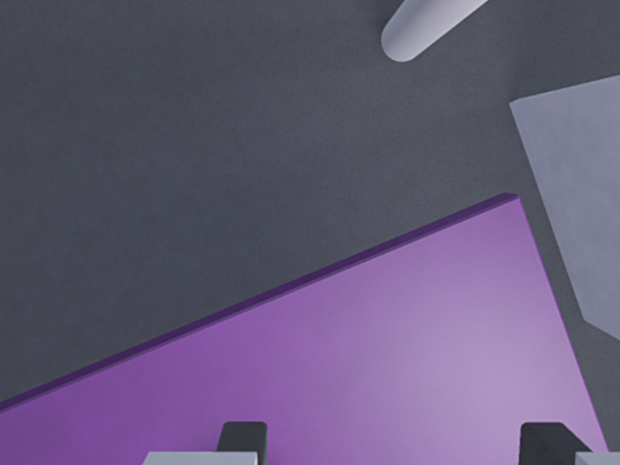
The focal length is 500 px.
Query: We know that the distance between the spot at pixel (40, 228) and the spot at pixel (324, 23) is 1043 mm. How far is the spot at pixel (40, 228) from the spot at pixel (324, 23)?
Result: 1043 mm.
